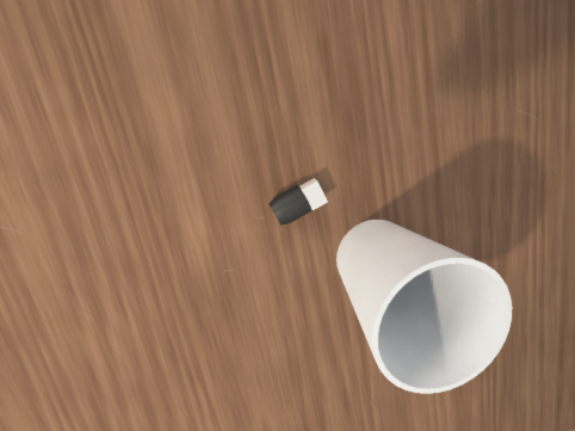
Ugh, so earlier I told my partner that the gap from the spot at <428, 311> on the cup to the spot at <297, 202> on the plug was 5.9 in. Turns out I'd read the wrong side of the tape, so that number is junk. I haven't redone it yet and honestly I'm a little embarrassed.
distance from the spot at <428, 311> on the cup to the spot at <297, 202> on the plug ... 4.4 in
